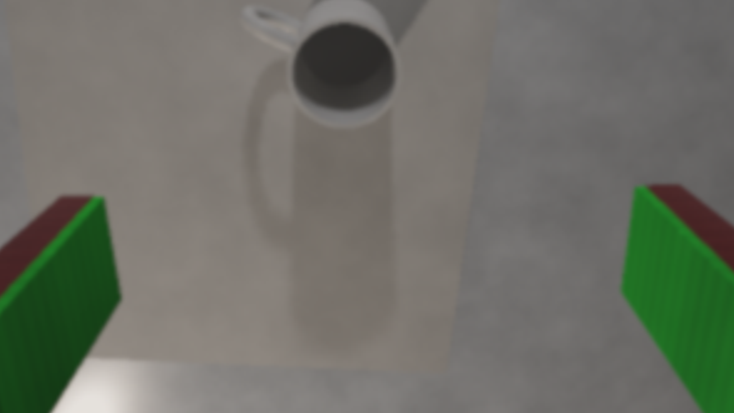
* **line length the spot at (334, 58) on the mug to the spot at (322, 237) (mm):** 145
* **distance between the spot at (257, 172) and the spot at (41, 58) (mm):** 172
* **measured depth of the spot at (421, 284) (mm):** 508
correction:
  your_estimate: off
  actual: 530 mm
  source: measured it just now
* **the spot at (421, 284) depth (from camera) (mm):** 530
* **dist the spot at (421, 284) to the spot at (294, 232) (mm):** 117
